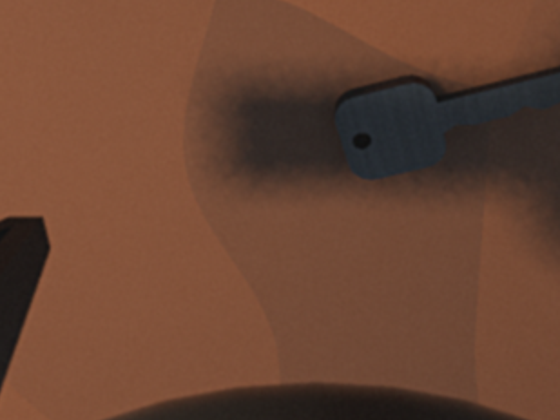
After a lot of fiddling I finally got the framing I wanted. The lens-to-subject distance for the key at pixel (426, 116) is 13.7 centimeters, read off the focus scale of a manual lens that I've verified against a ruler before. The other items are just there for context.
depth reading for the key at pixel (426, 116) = 13.7 centimeters
